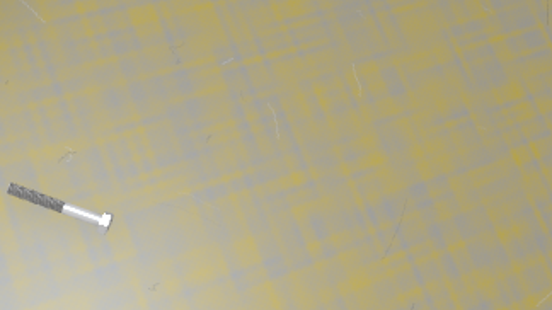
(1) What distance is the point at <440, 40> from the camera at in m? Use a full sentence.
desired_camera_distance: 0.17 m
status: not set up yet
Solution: Relative to the camera, the point at <440, 40> sits at a depth of 0.334 m.
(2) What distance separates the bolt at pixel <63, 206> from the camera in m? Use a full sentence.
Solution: Measured from the camera, the bolt at pixel <63, 206> is 0.279 m away.
